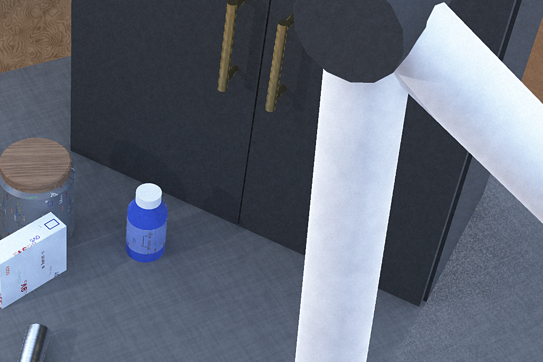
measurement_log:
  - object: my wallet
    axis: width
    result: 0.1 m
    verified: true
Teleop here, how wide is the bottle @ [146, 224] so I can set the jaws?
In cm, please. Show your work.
Depth ≈ 138.8 cm
Endpoints: (126, 221), (166, 223)
Span in the image = √((166 − 126)² + (223 − 221)²) = 40 px
Focal length ≈ 1180 px
Real span = depth × span in the image ÷ focal length = 138.8 × 40 ÷ 1180 = 4.7 cm
